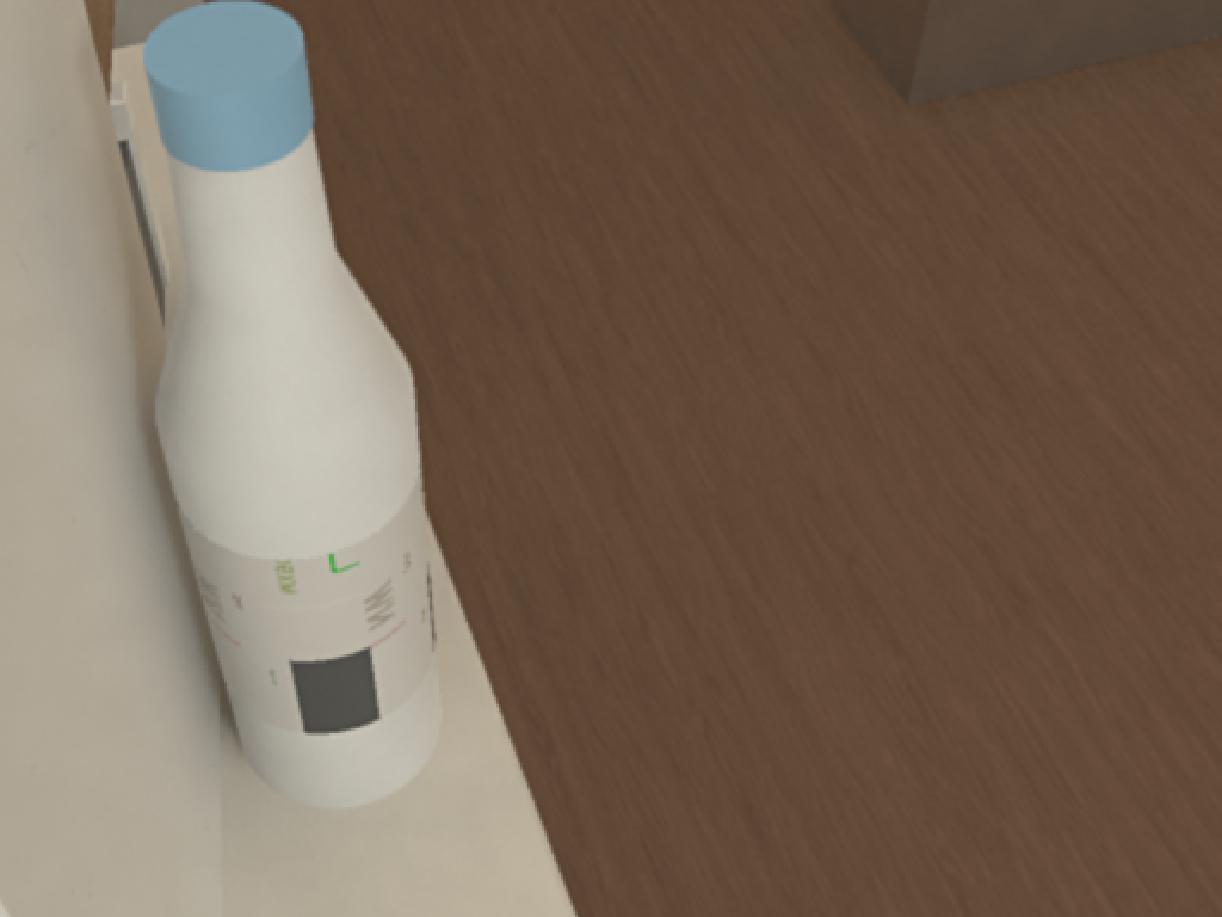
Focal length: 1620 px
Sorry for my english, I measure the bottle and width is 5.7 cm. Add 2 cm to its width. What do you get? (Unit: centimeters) 7.7 cm.
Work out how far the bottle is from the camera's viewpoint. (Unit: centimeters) About 34.7 cm.
